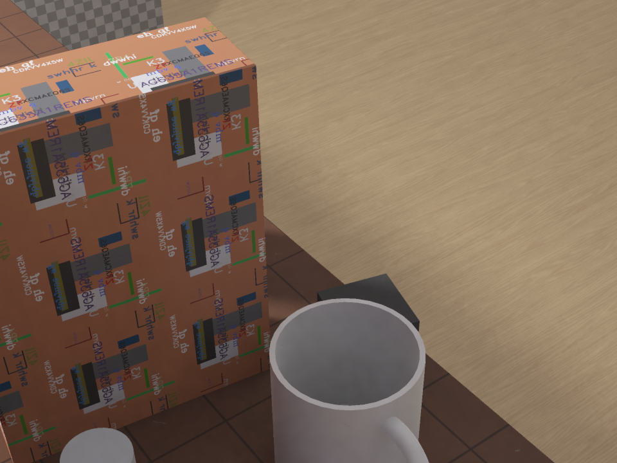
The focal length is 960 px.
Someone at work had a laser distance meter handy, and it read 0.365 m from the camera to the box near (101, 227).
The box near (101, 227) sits 0.365 m from the camera.
